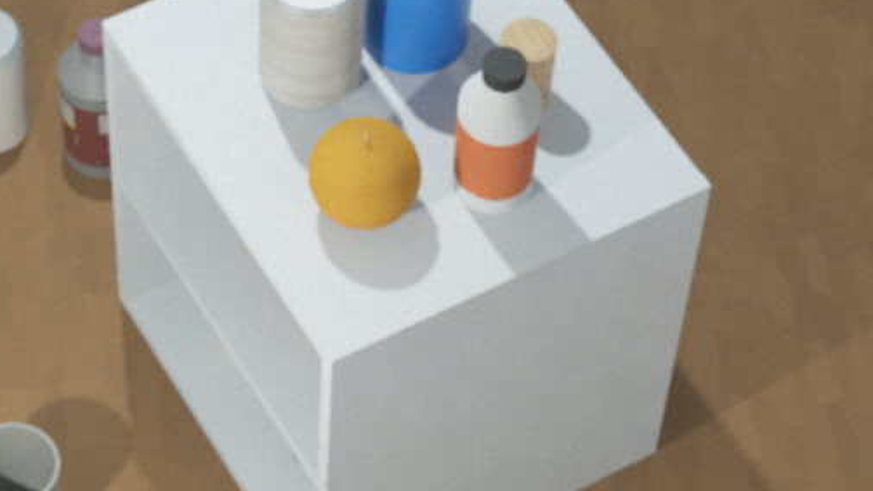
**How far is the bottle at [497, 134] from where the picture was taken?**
About 2.02 meters.

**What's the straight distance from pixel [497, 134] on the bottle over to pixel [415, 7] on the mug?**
About 0.13 meters.

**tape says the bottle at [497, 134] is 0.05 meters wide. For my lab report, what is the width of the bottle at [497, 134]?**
0.05 meters.

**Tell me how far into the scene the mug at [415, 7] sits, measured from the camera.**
About 1.96 meters.

